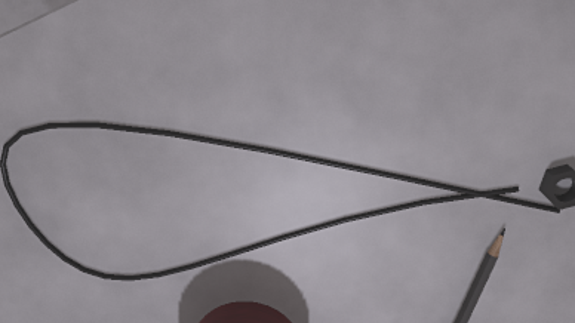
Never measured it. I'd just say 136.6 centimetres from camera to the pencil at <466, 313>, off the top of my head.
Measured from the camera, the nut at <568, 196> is 41 centimetres away.
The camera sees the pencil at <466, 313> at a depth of 43.9 centimetres.
